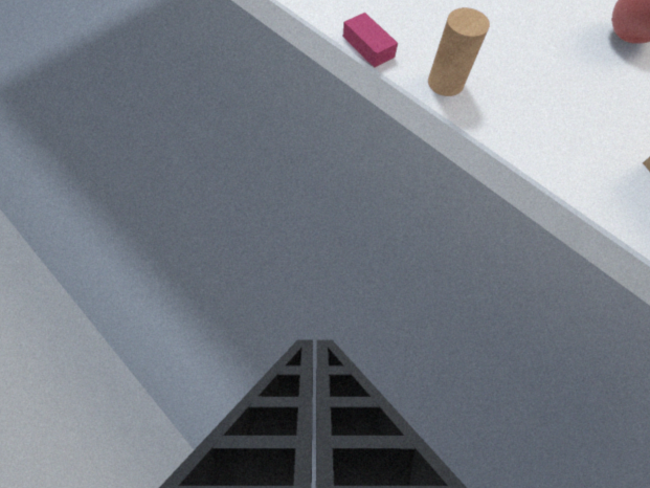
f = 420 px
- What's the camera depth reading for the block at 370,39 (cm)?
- 29.3 cm.
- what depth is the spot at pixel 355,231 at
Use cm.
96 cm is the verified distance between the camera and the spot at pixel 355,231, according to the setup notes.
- 96 cm.
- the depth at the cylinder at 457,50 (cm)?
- 25.6 cm.
